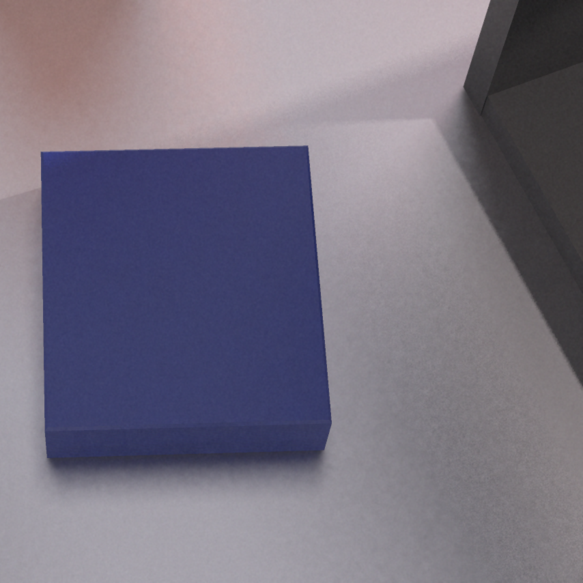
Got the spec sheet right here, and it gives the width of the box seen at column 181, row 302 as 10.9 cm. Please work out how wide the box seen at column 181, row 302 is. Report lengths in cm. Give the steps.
Real span: about 10.9 cm (your figure)
There's nothing to calculate: the width is 10.9 cm.
